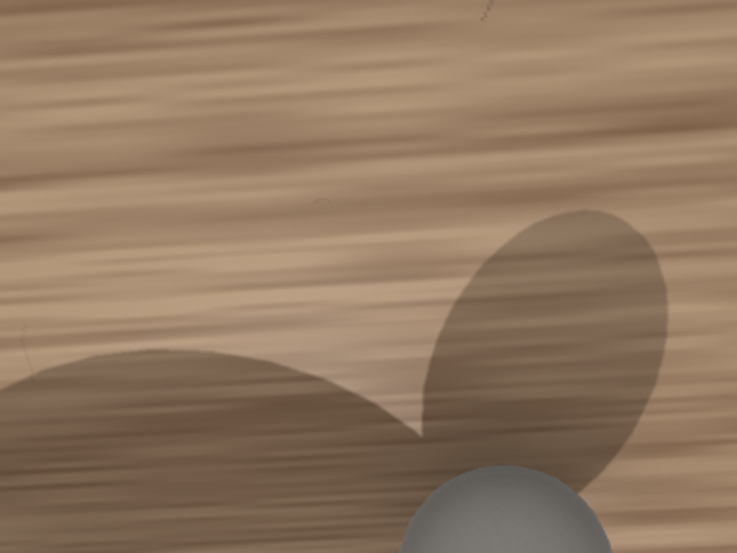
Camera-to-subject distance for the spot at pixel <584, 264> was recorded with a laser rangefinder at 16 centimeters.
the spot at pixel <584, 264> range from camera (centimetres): 16
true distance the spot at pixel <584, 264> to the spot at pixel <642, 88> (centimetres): 2.9
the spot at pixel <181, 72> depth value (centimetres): 14.7
